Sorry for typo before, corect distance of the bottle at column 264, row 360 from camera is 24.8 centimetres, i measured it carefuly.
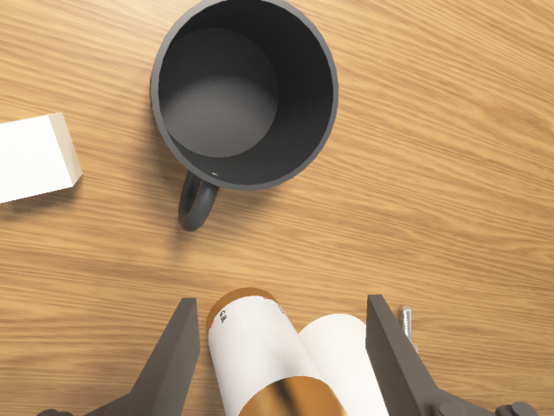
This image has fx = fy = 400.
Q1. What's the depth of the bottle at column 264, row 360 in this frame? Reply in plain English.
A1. It's 24.8 centimetres away.

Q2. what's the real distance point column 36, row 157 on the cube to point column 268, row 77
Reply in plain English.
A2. Straight line: 15.9 centimetres.

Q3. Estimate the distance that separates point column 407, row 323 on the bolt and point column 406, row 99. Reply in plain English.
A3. 20.7 centimetres

